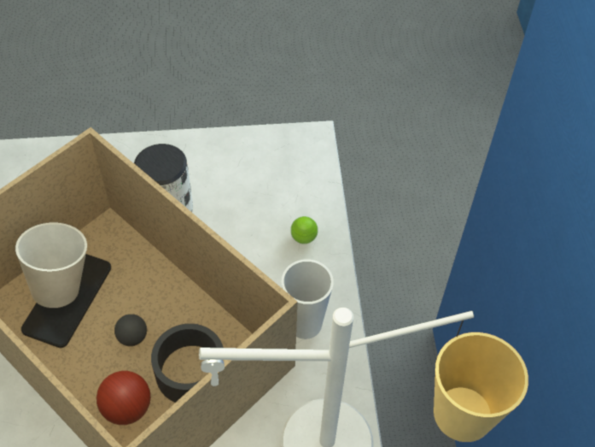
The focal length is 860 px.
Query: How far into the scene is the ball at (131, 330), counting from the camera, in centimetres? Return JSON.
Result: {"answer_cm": 110.2}
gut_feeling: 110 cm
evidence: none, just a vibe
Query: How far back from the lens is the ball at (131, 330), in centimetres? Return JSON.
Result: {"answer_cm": 110.2}
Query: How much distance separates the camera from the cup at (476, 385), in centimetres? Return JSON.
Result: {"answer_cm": 91.6}
